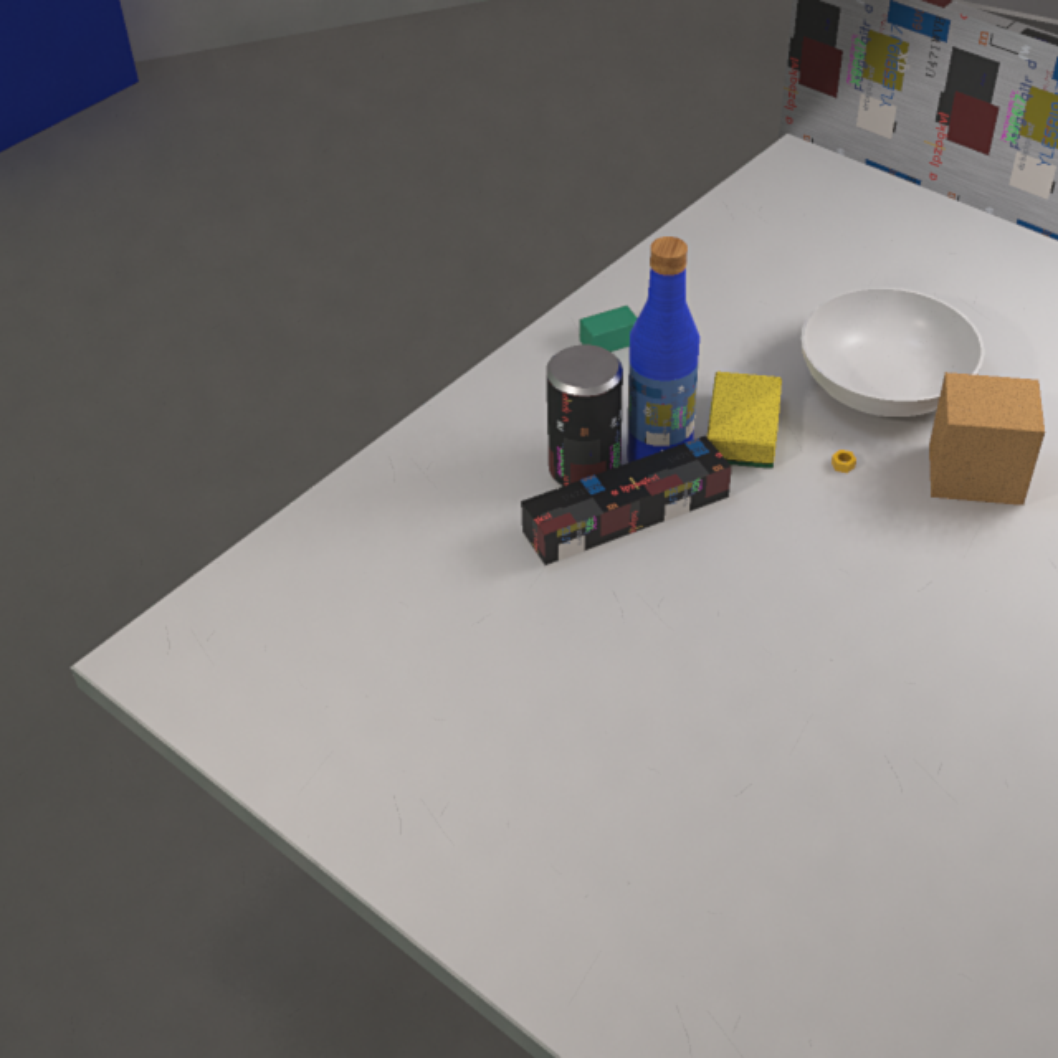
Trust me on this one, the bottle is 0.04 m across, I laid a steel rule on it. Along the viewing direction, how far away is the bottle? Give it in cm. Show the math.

Actual span ≈ 4.0 cm (your figure)
Edges: (630, 349), (698, 350)
Apparent span = √((698 − 630)² + (350 − 349)²) = 68 px
Focal length ≈ 1500 px
Depth = focal length × actual span ÷ apparent span = 1500 × 4.0 ÷ 68 = 88.2 cm
